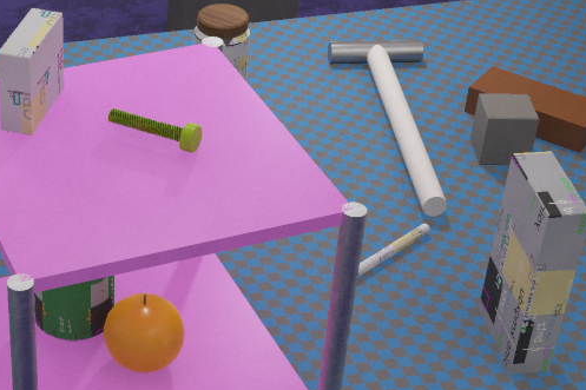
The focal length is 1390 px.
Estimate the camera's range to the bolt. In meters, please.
Approx. 1.115 m
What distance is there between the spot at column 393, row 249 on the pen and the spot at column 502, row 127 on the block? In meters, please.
Approx. 0.215 m
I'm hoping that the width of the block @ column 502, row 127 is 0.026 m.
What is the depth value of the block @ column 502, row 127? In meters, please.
Approx. 1.476 m
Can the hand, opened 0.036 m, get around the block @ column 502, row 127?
No
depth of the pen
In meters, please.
Approx. 1.375 m
